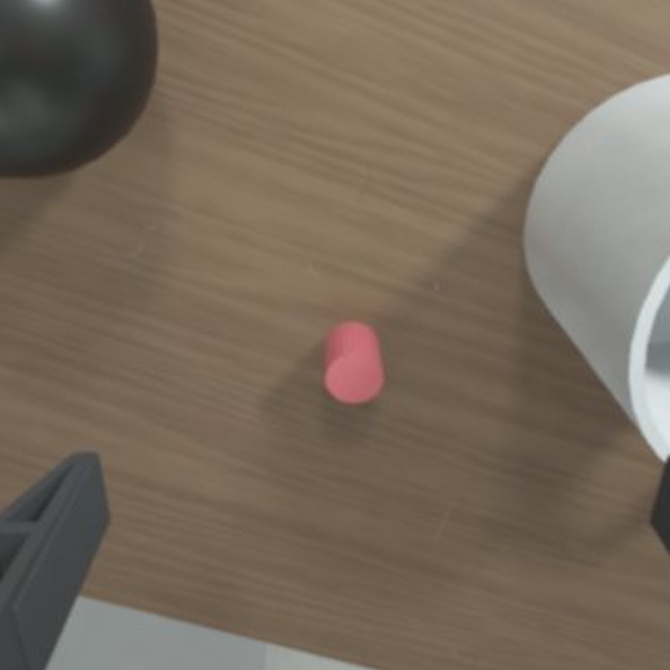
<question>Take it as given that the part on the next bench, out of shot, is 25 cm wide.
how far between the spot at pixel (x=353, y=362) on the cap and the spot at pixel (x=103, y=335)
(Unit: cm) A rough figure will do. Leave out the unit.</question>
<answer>9</answer>
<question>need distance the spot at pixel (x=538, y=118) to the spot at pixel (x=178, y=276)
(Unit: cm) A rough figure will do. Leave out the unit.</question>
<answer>12</answer>
